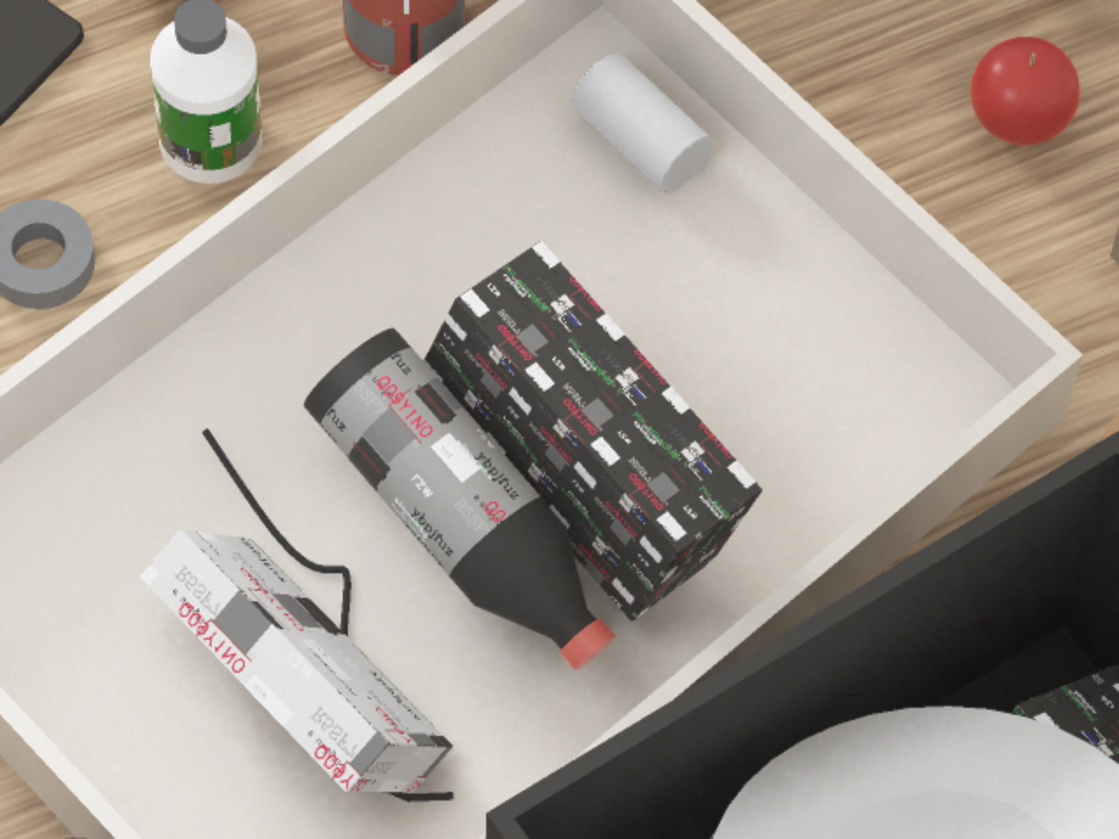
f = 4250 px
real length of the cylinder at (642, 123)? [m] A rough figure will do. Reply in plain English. around 0.1 meters
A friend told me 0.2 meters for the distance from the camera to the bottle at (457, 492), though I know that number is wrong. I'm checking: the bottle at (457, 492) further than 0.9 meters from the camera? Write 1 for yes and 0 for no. 1
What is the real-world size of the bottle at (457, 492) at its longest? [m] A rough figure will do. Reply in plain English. About 0.2 meters, I think.
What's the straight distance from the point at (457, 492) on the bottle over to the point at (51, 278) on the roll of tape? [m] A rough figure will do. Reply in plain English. Roughly 0.3 meters in a straight line.
